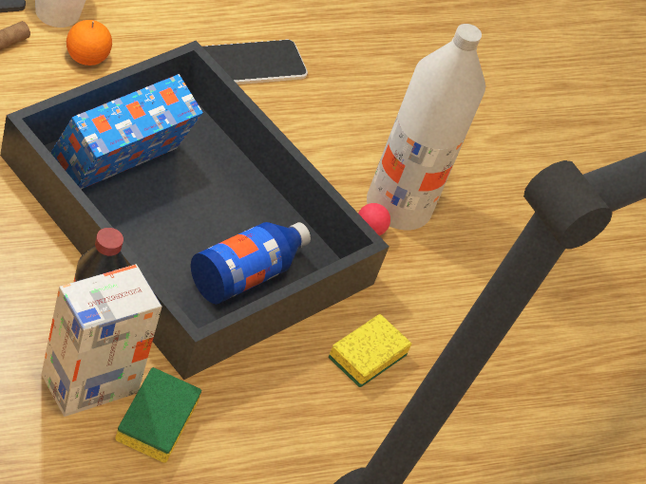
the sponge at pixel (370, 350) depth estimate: 2.18 m.
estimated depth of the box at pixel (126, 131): 2.25 m.
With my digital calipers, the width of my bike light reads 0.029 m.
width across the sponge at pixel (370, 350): 0.06 m.
